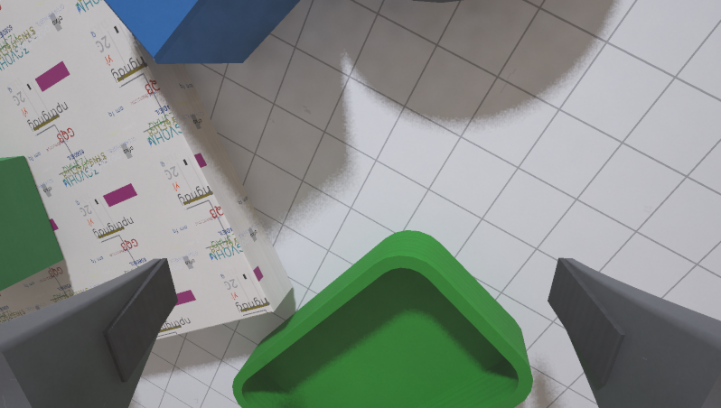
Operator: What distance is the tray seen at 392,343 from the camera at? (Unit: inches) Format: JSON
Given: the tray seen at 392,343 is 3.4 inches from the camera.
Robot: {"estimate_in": 3.4}
